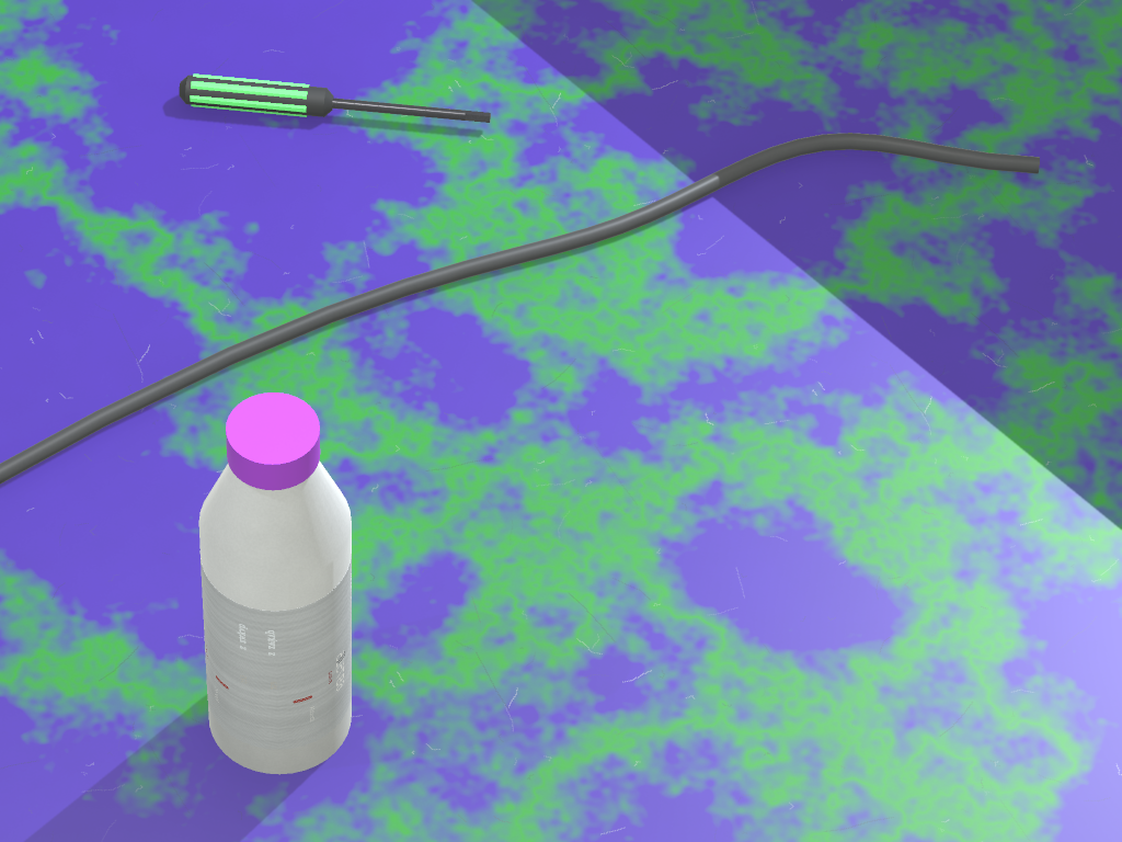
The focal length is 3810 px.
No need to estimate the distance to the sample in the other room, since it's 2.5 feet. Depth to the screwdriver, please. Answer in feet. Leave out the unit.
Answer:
5
